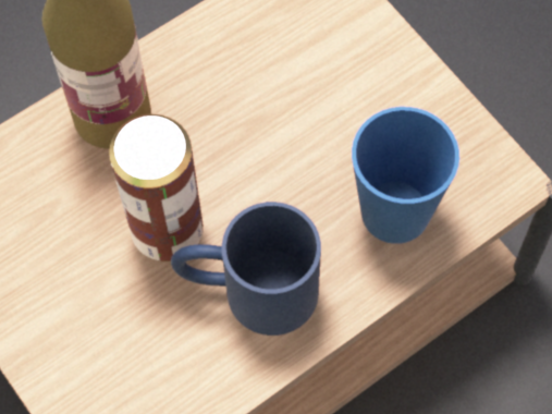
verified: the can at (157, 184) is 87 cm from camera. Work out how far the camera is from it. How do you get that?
Distance ~ 87.0 cm (given)
So the depth is 87.0 cm.
